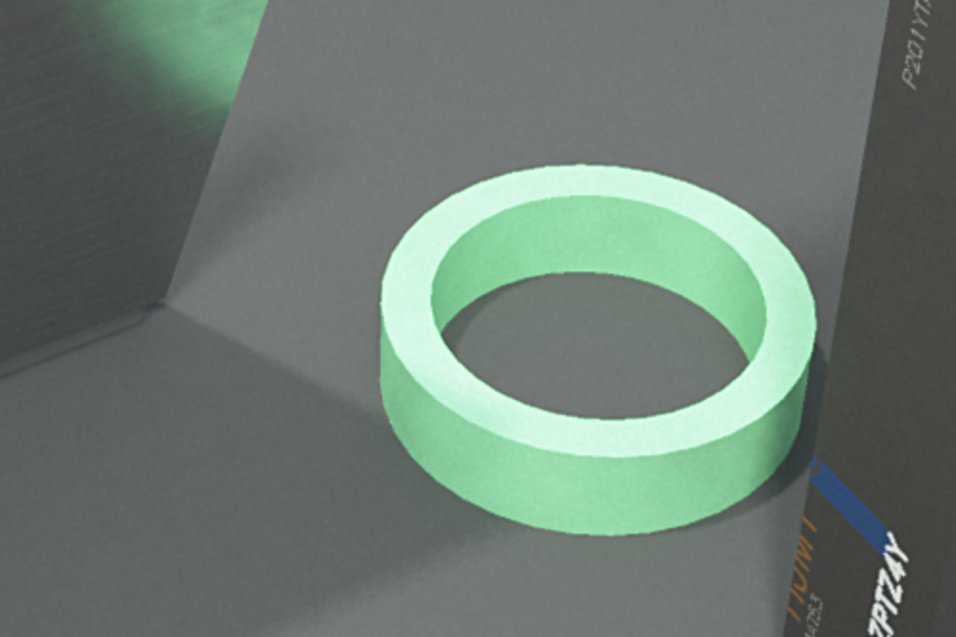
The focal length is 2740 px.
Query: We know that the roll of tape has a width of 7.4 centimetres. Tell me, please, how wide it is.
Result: 7.4 centimetres.
